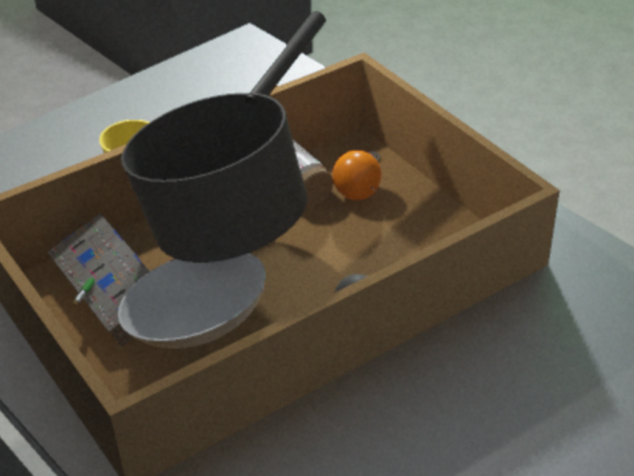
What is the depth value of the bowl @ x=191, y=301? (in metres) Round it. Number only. 1.3
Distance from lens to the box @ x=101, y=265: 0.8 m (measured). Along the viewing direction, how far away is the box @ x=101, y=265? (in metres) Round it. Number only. 0.8
